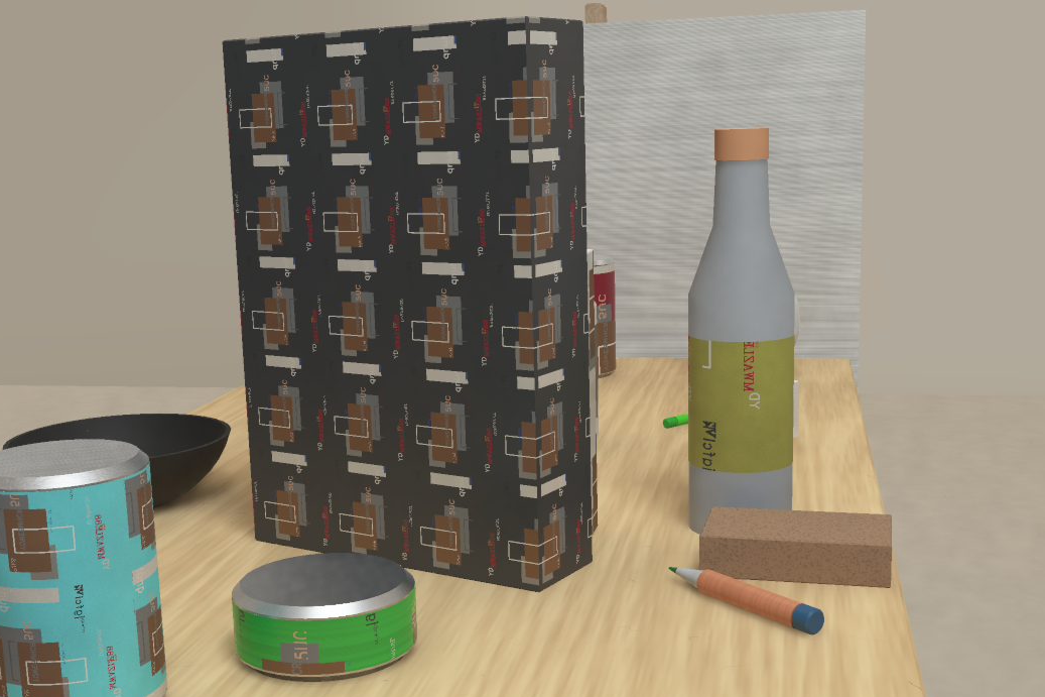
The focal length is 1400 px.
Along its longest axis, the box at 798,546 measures 97 millimeters.
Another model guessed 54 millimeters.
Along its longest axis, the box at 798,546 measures 97 millimeters.
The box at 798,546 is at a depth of 721 millimeters.
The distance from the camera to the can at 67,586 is 554 millimeters.
